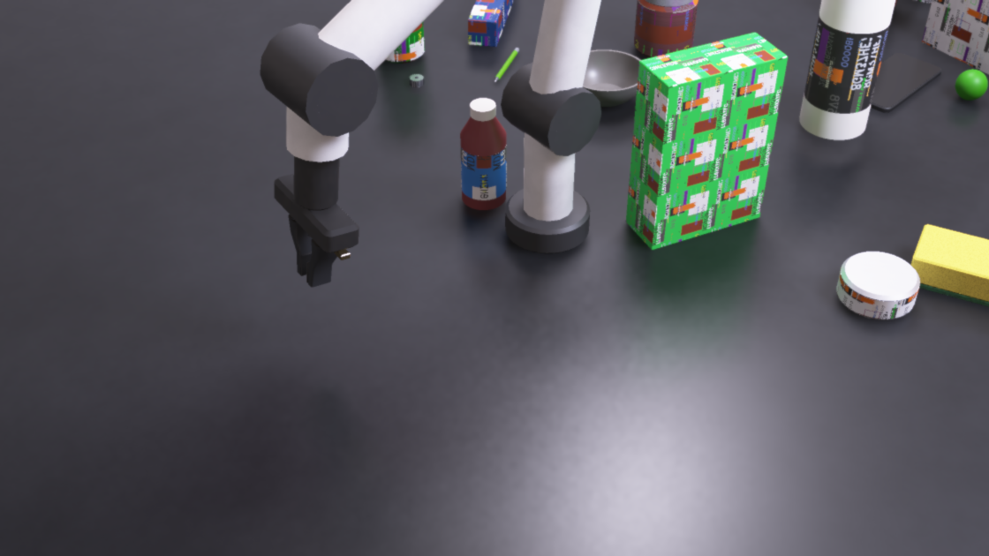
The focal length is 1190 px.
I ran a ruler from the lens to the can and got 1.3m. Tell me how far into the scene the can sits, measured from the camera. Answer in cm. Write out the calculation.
Distance ≈ 130.0 cm (your figure)
So the depth is 130.0 cm.
